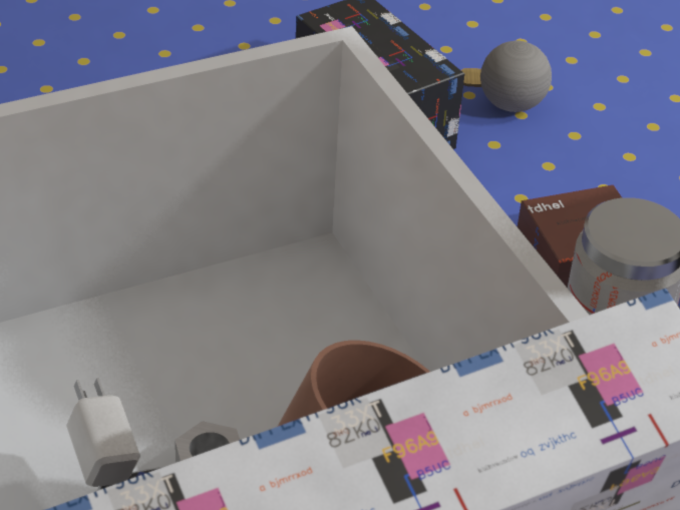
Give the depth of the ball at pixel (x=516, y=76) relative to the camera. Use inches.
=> about 48 inches
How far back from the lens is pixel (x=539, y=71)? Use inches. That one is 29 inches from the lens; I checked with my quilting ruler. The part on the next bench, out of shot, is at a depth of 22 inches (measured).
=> 29 inches
